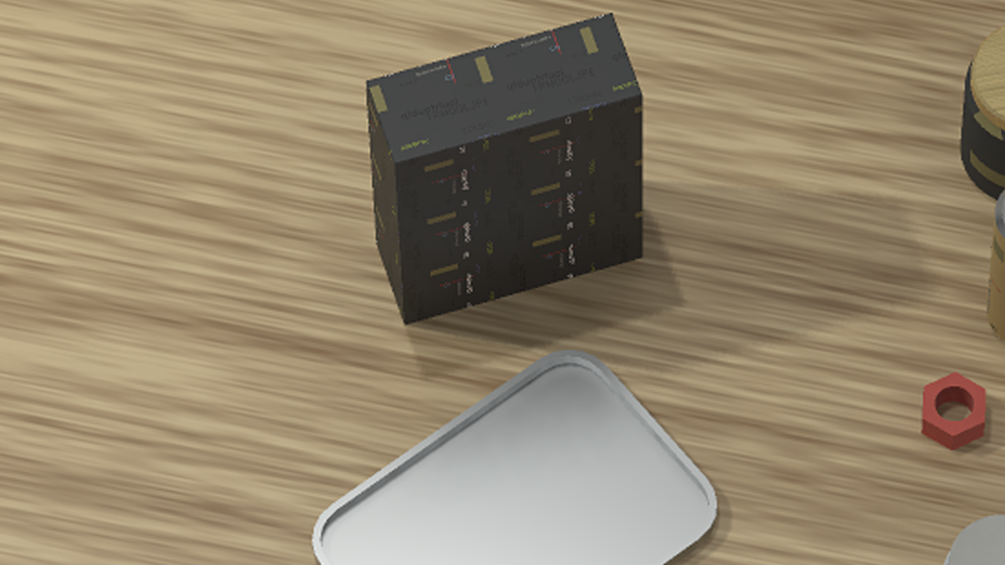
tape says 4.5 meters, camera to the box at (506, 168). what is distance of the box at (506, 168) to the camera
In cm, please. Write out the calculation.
Depth ≈ 450.0 cm (given)
So the depth is 450.0 cm.
